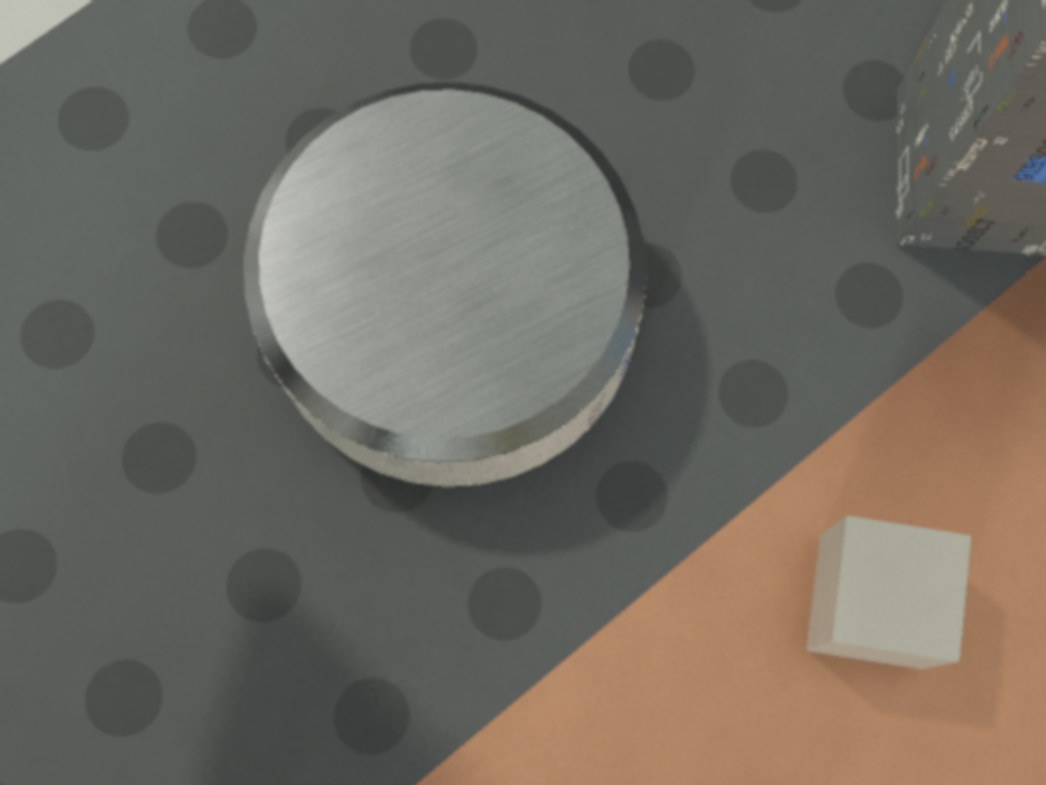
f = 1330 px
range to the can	0.277 m
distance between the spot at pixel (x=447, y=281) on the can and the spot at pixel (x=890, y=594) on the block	0.113 m
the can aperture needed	0.084 m
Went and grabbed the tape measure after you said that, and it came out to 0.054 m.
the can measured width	0.054 m
